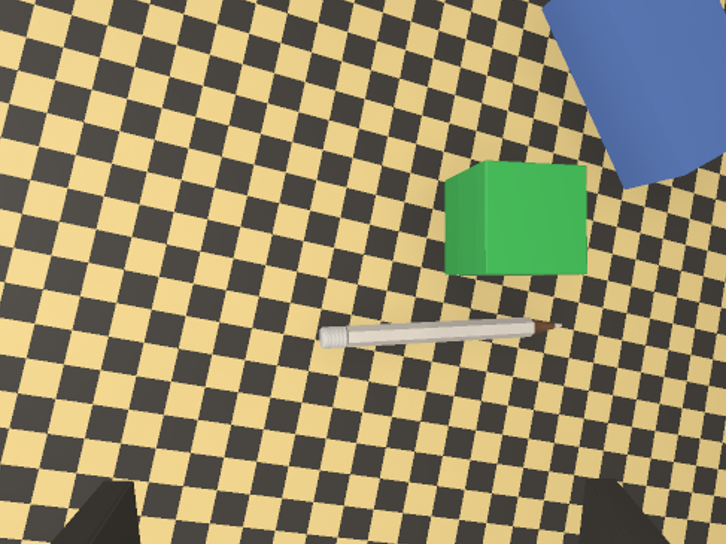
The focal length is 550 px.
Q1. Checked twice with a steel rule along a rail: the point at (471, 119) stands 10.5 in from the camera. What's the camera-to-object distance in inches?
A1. 10.5 in

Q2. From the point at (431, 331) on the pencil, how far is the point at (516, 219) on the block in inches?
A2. 2.6 in

